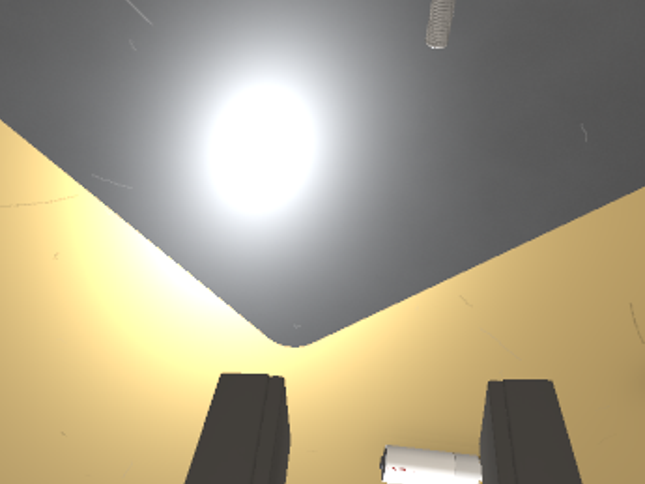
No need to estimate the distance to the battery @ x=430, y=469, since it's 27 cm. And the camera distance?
27 cm
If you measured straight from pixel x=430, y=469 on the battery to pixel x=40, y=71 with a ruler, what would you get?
17.6 cm
